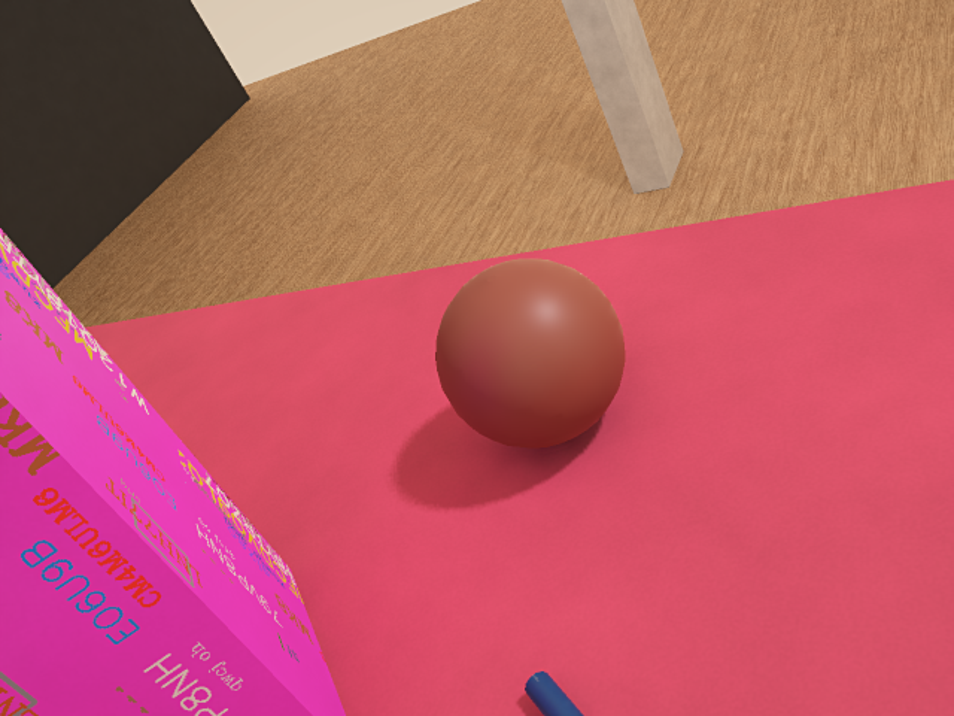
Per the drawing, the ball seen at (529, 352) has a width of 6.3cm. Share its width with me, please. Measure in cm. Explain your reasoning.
Real size = 6.3 cm (from the question)
So the width is 6.3 cm.
